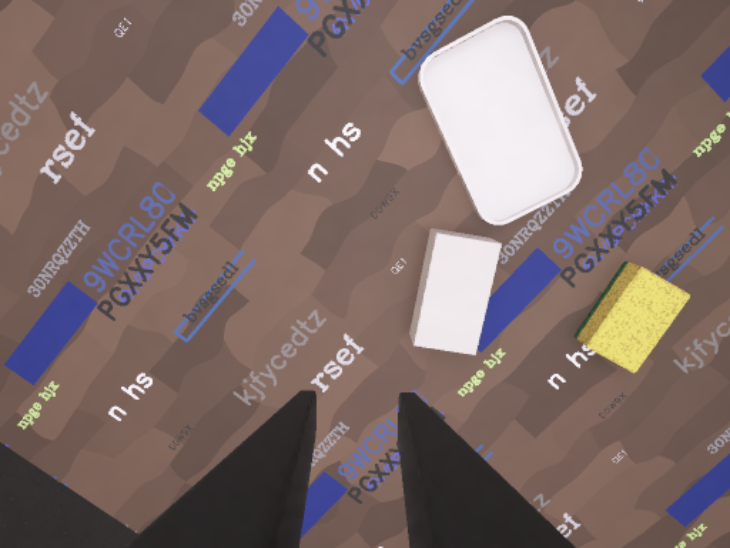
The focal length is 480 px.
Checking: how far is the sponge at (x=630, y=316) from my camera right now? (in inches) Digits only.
17.6
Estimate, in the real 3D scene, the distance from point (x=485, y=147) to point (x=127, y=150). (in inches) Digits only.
12.8
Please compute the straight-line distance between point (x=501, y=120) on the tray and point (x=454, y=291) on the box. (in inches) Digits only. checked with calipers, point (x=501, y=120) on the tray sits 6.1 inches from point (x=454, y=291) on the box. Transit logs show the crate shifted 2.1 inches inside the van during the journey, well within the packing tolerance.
6.1
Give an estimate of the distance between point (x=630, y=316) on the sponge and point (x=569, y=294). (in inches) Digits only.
2.1
